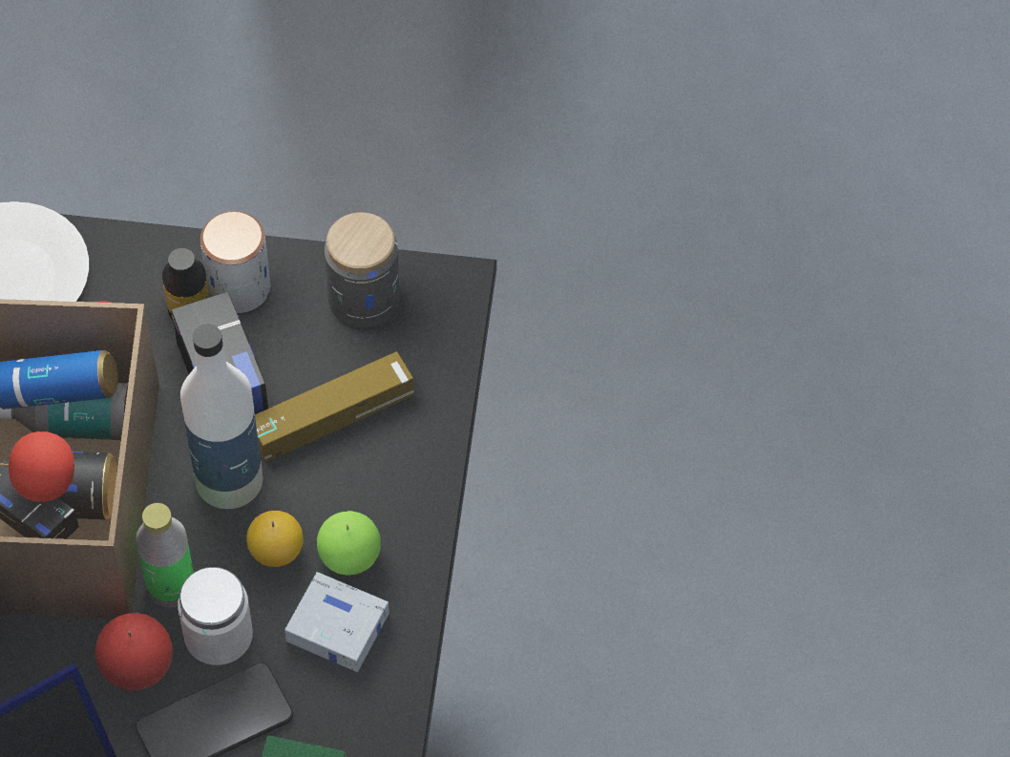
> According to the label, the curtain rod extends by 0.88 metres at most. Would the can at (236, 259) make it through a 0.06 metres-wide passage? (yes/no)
no
